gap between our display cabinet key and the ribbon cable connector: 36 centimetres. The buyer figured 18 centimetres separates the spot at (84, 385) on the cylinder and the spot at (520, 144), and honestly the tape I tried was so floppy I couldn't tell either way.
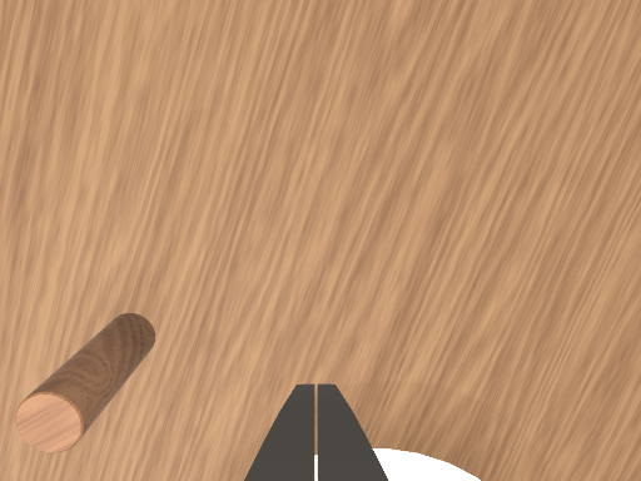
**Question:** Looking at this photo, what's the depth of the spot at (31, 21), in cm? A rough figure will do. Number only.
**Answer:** 23

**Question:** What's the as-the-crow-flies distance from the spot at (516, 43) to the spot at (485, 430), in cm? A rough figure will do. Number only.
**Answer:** 20

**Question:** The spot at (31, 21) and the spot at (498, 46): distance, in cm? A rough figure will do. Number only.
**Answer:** 22

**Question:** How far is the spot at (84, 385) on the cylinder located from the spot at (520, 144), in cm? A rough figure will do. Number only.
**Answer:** 22

